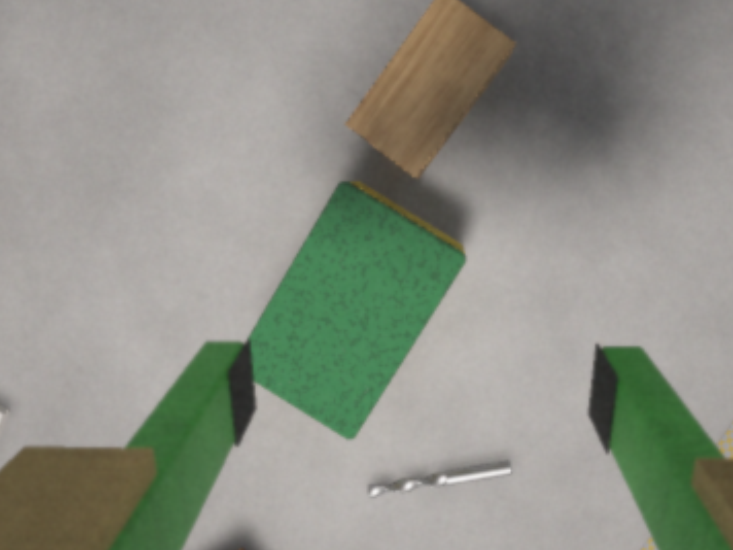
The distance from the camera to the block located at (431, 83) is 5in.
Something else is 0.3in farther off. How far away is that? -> 5.3in
